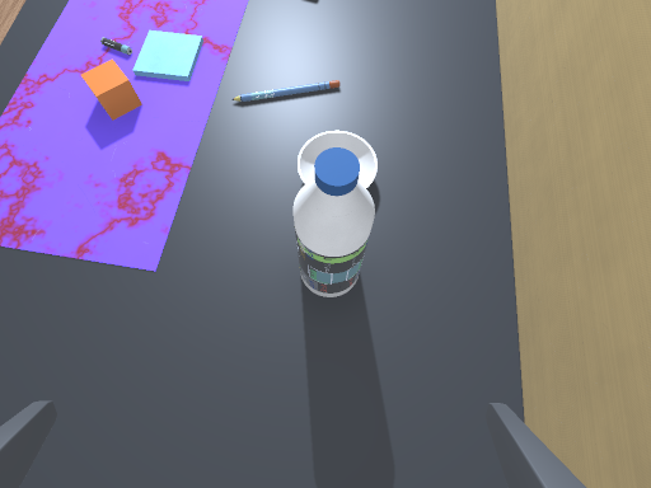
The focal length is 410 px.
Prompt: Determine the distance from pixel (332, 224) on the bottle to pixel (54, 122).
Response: approximately 439mm

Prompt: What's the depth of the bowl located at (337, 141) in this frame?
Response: approximately 504mm

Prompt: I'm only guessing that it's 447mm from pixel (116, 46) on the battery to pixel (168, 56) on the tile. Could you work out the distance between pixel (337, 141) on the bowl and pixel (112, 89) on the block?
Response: approximately 276mm

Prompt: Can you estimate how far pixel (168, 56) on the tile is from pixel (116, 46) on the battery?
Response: approximately 75mm

